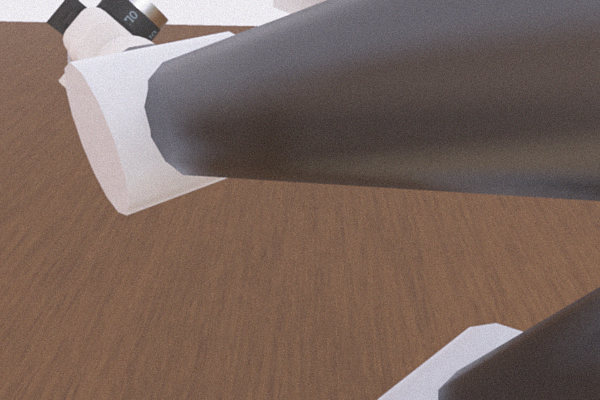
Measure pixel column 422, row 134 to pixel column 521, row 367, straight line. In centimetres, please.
approx. 10.9 centimetres
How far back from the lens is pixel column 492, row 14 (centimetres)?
approx. 11.7 centimetres
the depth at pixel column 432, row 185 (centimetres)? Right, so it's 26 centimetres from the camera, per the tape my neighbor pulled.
26 centimetres
